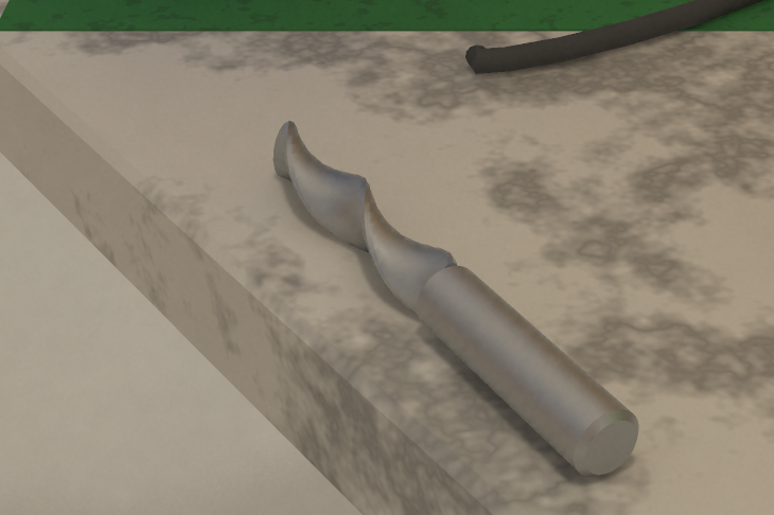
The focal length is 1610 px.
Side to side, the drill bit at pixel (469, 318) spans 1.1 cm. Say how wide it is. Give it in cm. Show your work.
Real span: about 1.1 cm (given)
No estimate is needed, so the answer is 1.1 cm.
